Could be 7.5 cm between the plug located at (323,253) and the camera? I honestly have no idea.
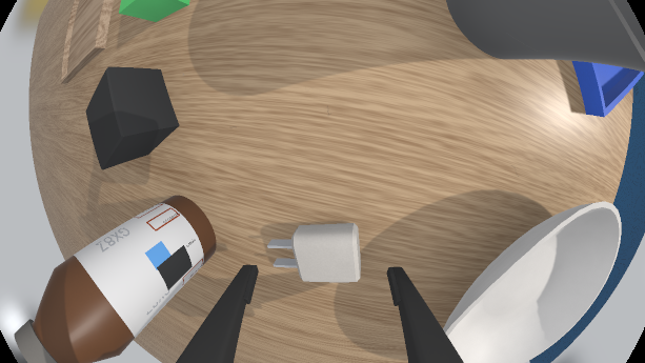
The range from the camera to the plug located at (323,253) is 9.7 cm.
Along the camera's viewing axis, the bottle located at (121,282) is 6 cm out.
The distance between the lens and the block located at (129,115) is 7.6 cm.
